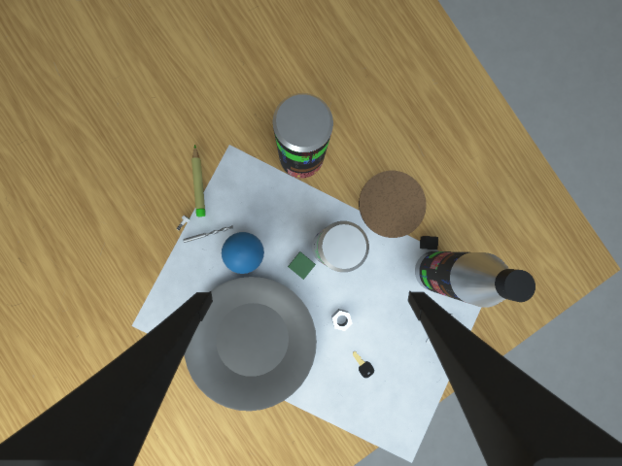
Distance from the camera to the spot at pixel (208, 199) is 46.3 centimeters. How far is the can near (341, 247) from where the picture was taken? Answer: 31.8 centimeters
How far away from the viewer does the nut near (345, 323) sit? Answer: 45.5 centimeters
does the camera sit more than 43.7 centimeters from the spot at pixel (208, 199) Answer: yes
